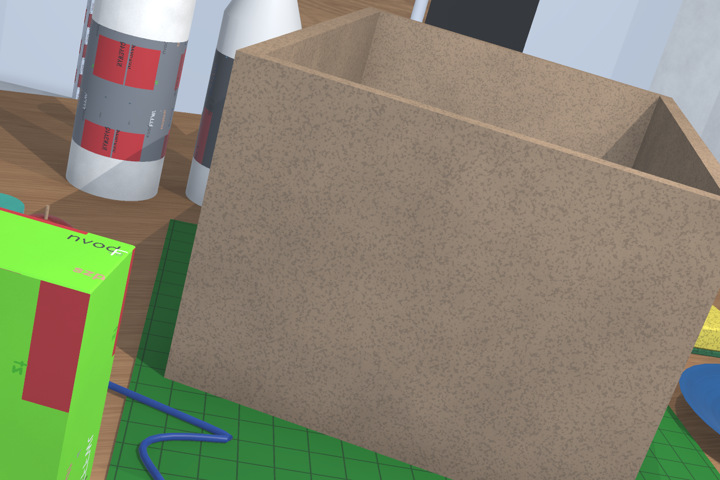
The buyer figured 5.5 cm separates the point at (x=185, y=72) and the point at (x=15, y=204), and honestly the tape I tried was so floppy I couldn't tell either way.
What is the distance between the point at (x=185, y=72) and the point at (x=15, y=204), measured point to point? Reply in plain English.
approx 298.1 cm
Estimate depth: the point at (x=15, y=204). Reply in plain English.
It's about 48.3 cm away.
